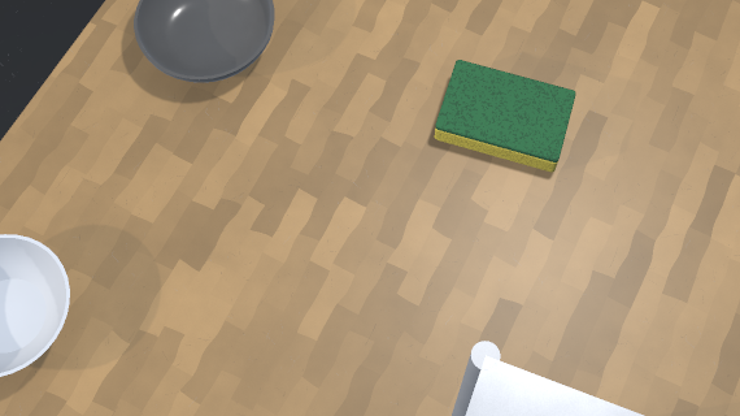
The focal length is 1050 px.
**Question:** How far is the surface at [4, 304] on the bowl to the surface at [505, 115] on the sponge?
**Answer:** Around 457 millimeters, point to point.

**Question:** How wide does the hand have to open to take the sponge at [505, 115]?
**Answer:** Something like 77 millimeters.

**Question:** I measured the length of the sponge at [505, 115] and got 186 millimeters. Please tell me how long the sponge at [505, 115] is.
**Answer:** 186 millimeters end to end.

